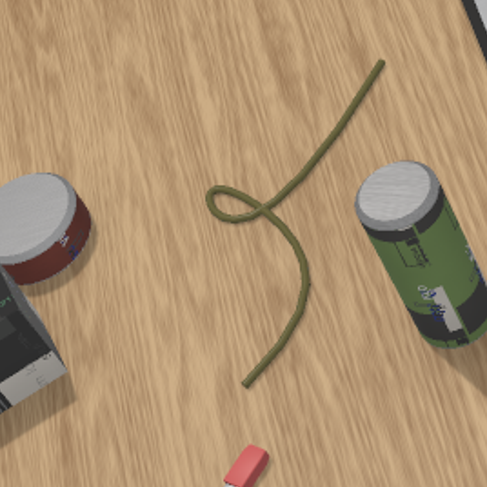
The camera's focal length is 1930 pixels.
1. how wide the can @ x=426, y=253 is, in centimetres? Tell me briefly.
The can @ x=426, y=253 measures 5.2 cm across.
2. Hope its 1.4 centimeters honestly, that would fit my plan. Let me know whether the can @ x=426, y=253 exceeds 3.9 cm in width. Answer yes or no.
Yes
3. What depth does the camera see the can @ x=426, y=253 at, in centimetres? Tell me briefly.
Measured from the camera, the can @ x=426, y=253 is 116.4 cm away.
